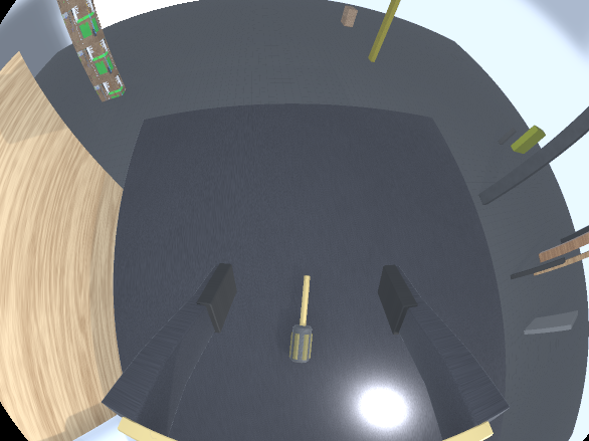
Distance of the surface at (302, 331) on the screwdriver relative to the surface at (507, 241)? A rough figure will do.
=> That's roughly 181 cm.
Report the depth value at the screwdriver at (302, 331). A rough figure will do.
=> 25 cm.
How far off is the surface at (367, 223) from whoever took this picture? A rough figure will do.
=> Looks like 34 cm.
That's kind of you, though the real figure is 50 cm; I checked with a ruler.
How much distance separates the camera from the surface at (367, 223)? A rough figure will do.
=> According to the information above, 50 cm.
